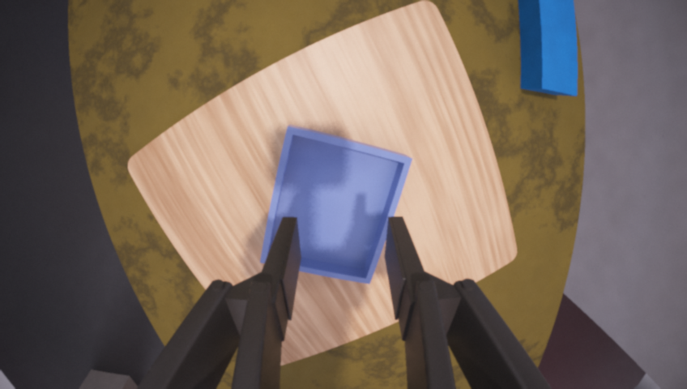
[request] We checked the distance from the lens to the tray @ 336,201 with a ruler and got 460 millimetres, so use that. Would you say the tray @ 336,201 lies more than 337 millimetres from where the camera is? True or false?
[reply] True
